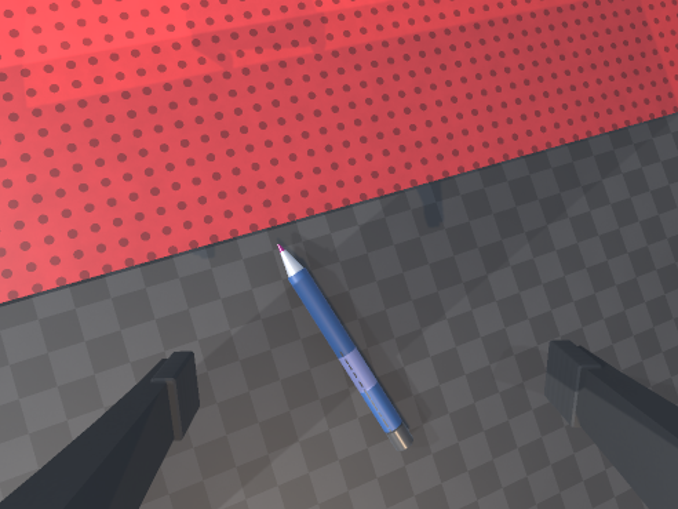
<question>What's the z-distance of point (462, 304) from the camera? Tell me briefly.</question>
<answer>About 230 mm from the camera.</answer>
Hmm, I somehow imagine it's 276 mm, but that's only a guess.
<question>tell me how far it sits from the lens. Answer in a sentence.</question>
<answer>The camera is 230 mm from point (462, 304).</answer>
